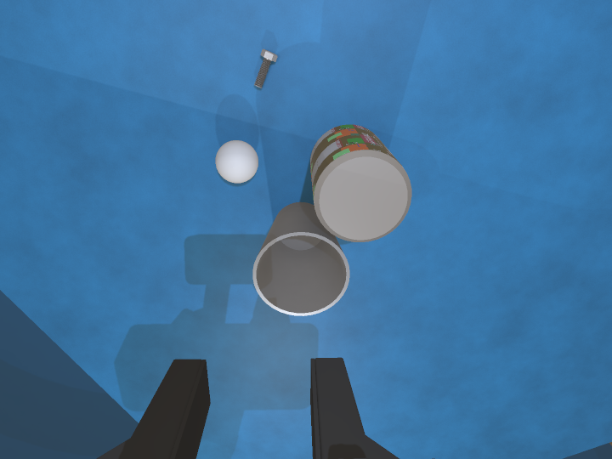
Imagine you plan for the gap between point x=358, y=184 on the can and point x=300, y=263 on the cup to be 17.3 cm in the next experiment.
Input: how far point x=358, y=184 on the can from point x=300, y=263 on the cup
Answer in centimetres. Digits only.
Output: 14.5
